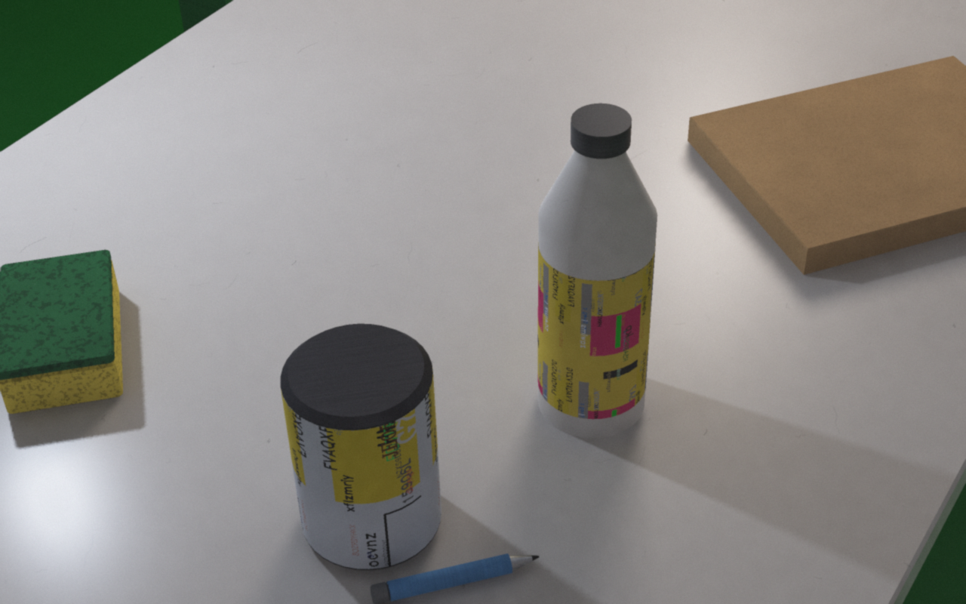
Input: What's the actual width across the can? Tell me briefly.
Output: Roughly 7.1cm.
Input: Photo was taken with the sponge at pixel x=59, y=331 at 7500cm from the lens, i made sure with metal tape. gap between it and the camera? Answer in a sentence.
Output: 7500cm can't be right. It looks like about 84.7cm.
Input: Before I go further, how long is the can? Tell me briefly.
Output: around 12.6cm
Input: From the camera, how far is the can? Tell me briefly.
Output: Looks like 68.7cm.
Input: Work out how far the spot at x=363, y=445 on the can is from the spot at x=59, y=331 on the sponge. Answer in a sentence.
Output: They're about 25.3cm apart.
